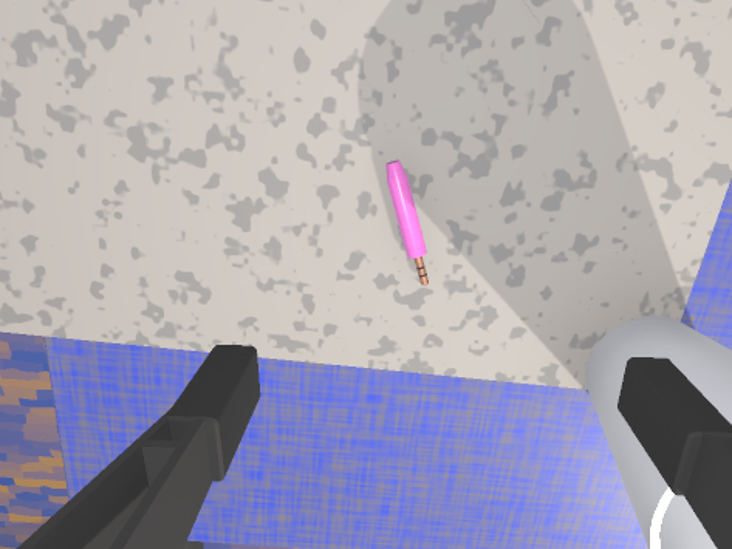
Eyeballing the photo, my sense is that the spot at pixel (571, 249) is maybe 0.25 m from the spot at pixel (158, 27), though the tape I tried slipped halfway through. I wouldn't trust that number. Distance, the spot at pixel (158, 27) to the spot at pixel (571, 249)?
0.182 m

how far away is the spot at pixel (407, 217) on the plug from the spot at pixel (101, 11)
0.133 m

